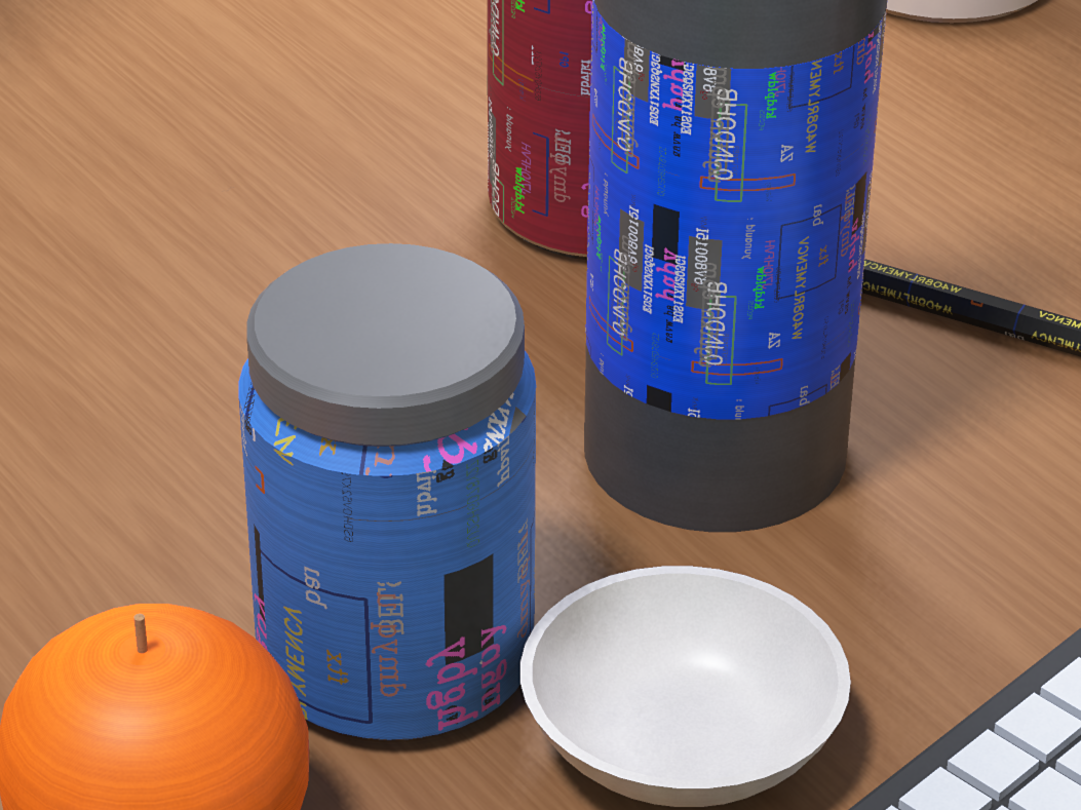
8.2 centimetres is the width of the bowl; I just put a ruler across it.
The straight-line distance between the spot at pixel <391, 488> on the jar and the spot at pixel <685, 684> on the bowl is 11.4 centimetres.
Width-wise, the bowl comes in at 8.2 centimetres.
